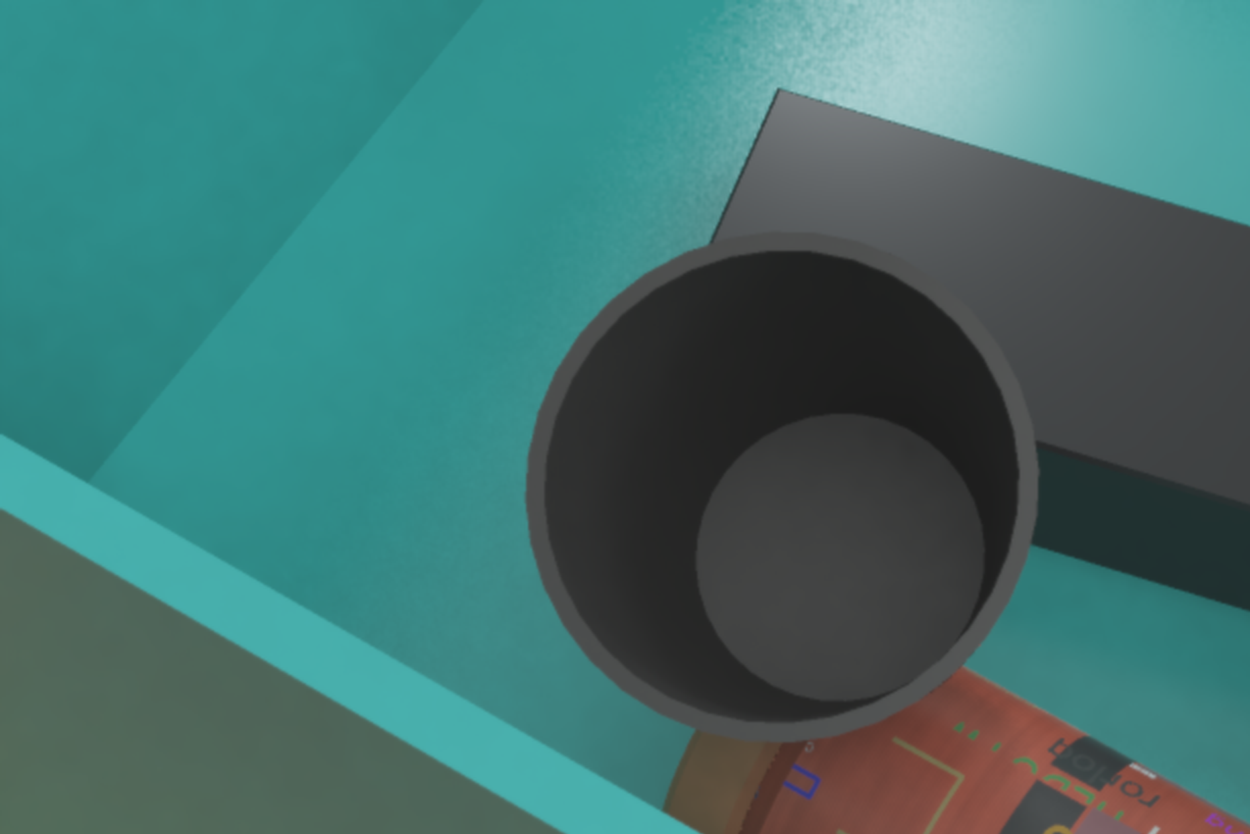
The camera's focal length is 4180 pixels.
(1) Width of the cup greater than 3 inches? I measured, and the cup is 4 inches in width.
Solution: Yep
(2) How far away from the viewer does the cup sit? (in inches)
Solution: 36 inches
